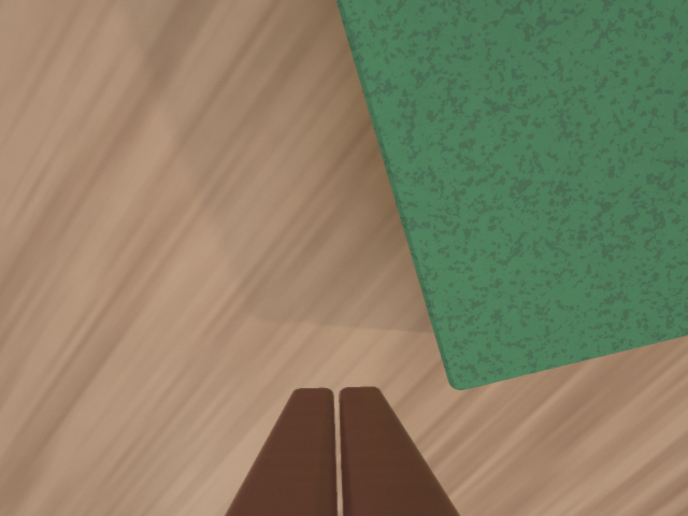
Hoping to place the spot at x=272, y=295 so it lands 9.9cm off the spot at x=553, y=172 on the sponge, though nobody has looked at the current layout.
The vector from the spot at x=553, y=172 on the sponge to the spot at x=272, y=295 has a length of 7.5cm.
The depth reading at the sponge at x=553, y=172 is 12.8cm.
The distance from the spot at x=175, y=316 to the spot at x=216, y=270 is 1.8cm.
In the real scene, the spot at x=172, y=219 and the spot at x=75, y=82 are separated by 3.8cm, point to point.
